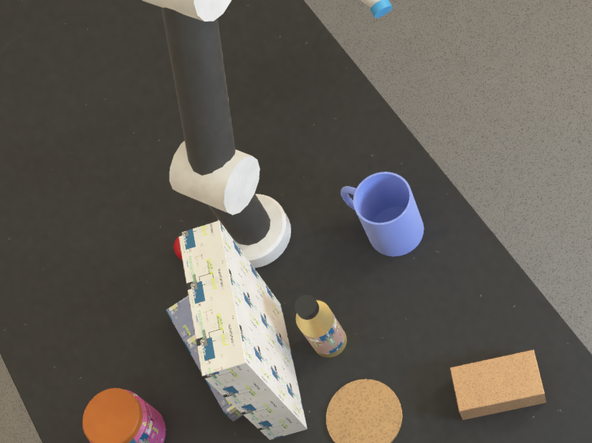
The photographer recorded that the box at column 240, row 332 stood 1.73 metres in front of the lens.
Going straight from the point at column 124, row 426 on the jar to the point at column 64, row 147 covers 0.74 metres.
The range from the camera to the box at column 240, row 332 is 1.73 metres.
